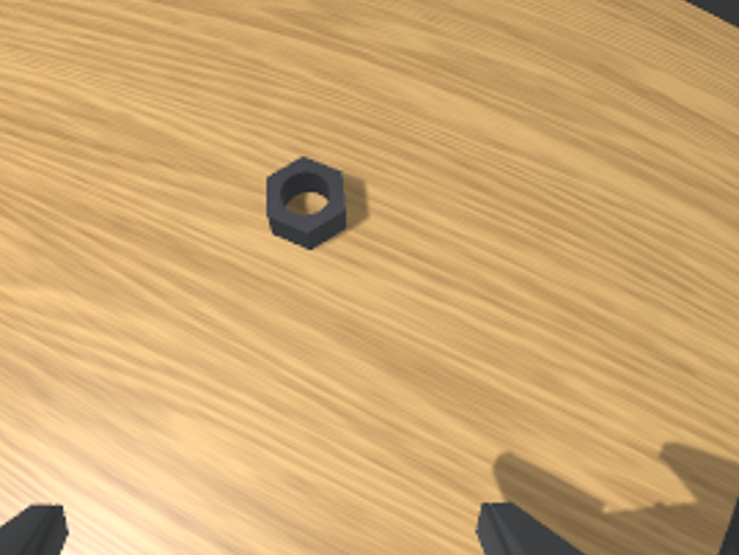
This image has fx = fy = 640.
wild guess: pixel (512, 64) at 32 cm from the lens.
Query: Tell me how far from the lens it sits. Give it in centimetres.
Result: 37.7
